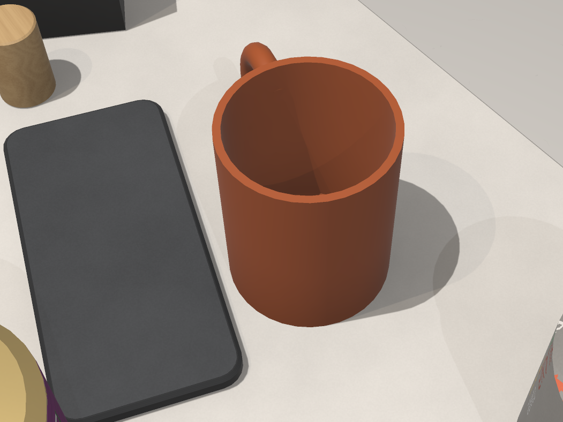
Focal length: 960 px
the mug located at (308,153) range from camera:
39.5 centimeters.
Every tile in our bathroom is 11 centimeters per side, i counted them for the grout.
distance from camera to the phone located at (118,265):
39.2 centimeters.
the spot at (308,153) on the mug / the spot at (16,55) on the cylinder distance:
14 centimeters.
